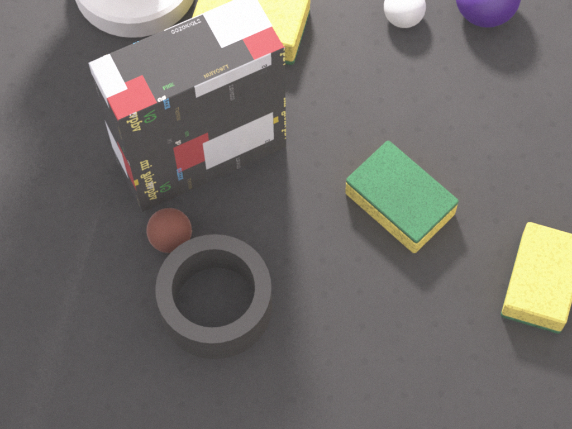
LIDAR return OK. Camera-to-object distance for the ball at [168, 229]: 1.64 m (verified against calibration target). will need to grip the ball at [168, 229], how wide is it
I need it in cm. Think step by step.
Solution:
Depth = 164.0 cm (your figure)
Endpoints: (150, 241), (186, 216)
Span in the image = √((186 - 150)² + (241 - 216)²) = 44 px
Focal length ≈ 1330 px
Physical span = depth · span in the image / focal length = 164.0 · 44 / 1330 = 5.4 cm
